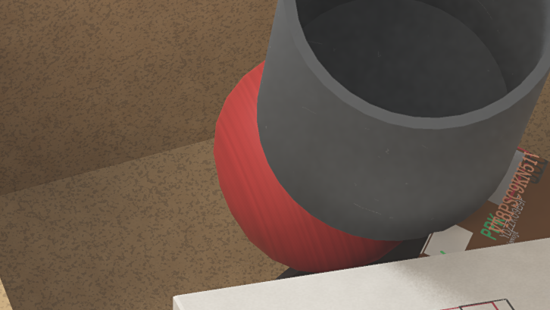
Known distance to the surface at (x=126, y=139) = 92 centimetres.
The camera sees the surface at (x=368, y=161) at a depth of 74.9 centimetres.
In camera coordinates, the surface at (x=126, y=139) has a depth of 92 centimetres.
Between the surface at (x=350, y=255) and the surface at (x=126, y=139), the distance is 10.3 centimetres.
